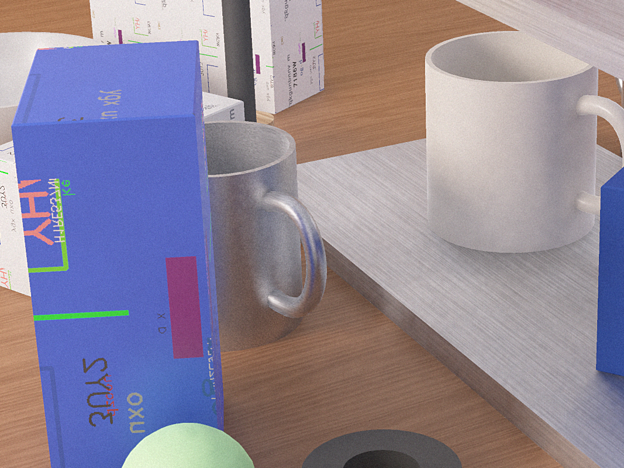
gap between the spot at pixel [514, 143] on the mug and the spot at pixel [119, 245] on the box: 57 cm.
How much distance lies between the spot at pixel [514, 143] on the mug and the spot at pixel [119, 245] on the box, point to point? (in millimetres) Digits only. 570
